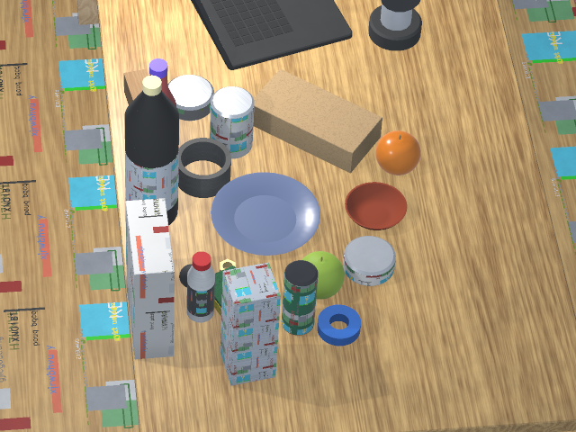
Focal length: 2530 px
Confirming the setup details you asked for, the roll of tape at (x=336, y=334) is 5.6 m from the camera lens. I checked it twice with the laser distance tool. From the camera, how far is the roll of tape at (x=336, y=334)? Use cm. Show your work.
Distance from the camera = 560.0 cm (as stated)
So the depth is 560.0 cm.
